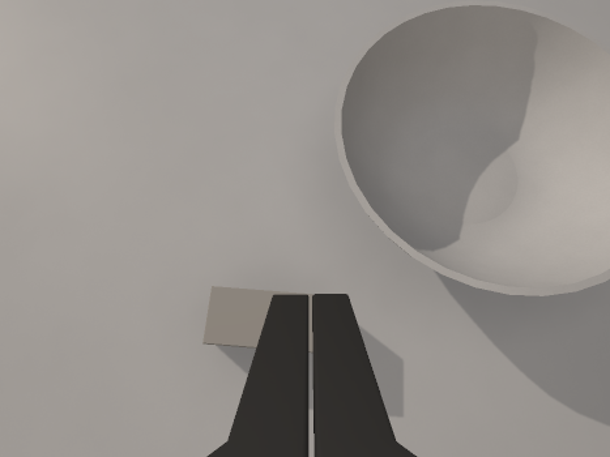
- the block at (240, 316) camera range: 15 cm
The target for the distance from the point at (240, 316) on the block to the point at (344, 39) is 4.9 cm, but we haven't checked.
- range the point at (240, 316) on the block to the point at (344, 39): 17.8 cm
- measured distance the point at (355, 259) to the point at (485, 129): 10.4 cm
